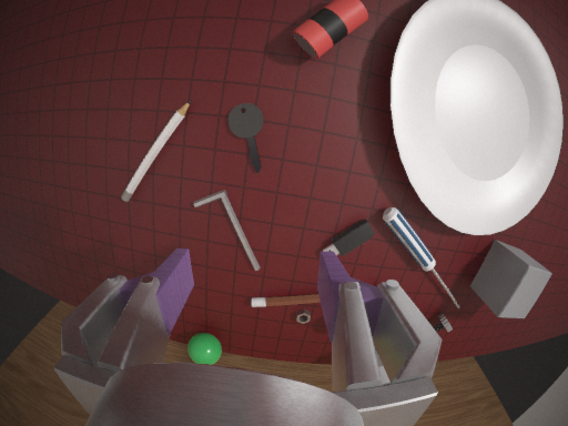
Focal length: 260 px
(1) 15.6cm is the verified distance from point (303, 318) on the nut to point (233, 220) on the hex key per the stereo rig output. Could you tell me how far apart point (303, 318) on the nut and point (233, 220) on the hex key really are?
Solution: 15.6cm
